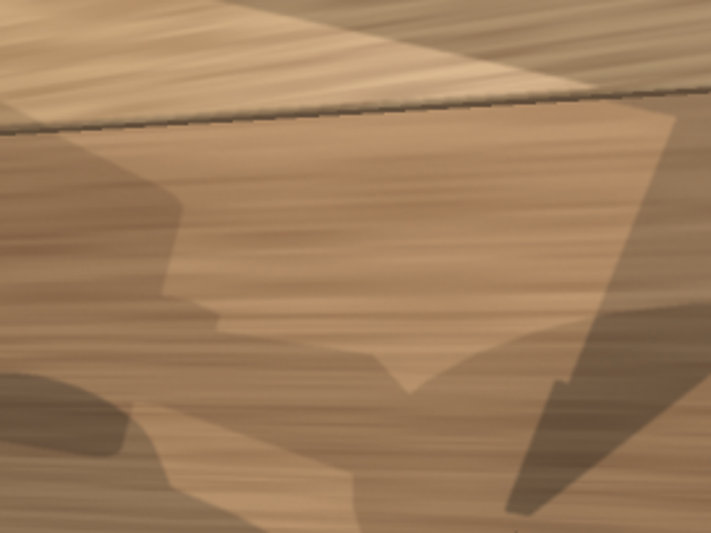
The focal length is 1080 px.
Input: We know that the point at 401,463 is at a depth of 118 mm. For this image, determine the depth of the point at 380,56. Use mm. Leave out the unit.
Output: 79
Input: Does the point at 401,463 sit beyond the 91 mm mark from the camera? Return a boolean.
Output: true
